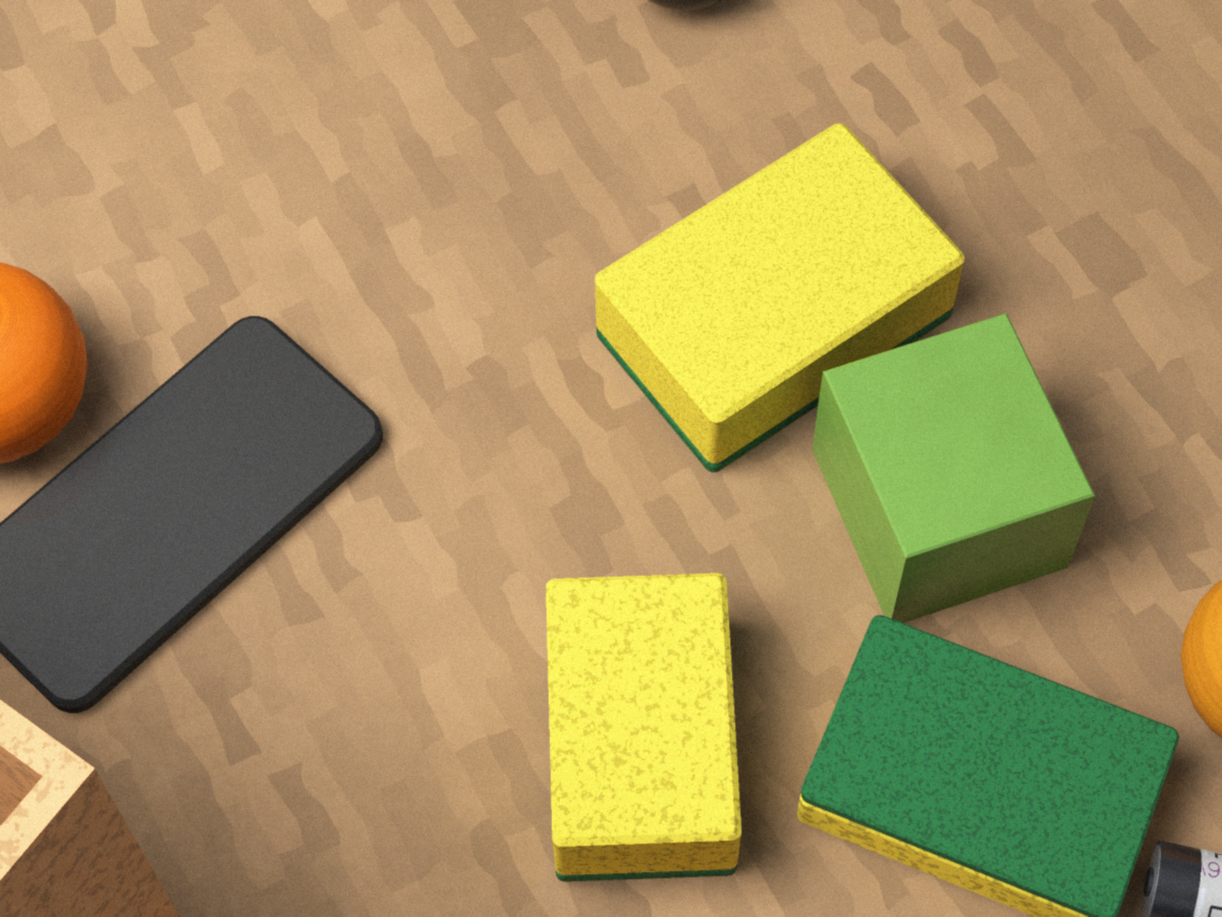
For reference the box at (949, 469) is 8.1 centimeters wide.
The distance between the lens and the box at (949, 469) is 79 centimeters.
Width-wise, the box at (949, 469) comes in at 8.1 centimeters.
